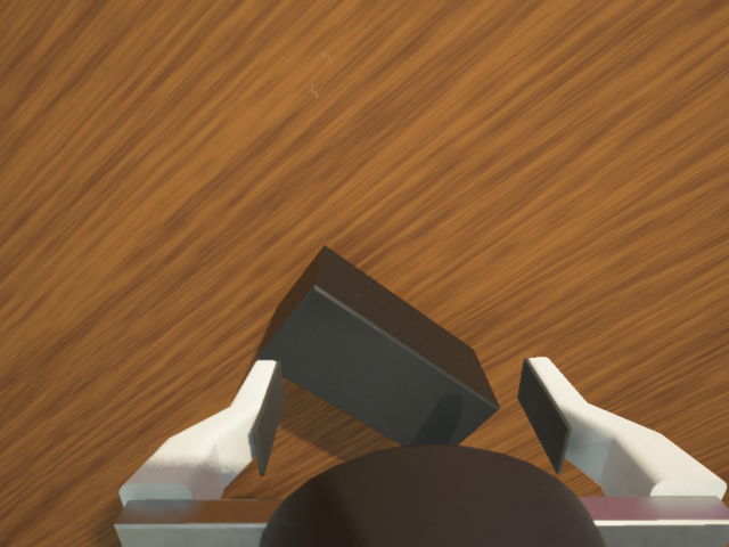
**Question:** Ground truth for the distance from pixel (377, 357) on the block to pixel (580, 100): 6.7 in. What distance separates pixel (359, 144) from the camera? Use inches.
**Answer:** That's 8.4 in.

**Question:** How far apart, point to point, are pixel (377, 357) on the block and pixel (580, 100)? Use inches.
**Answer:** I get 6.7 in.

